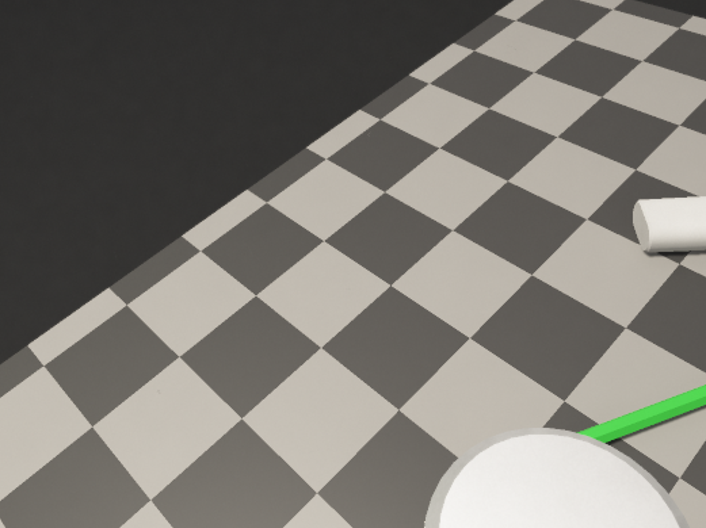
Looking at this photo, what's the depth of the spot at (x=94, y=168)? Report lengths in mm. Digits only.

1526

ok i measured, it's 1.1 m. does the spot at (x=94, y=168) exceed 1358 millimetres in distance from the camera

No.

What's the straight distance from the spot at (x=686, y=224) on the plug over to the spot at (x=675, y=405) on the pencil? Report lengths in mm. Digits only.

77

